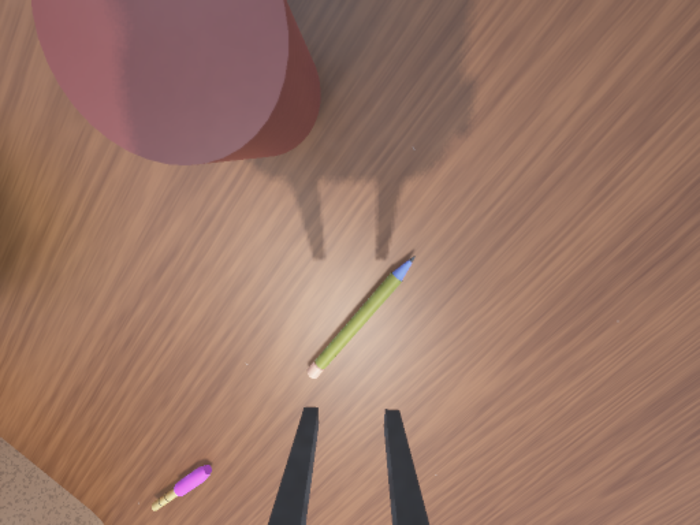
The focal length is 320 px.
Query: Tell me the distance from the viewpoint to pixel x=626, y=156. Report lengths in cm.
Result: 16 cm
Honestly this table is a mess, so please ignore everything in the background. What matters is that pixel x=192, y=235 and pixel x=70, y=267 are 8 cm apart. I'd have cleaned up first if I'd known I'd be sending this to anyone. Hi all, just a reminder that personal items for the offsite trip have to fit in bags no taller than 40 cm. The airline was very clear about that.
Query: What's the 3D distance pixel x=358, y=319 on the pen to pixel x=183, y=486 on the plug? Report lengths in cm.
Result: 20 cm
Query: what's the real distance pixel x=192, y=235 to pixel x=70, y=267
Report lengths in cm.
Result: 8 cm
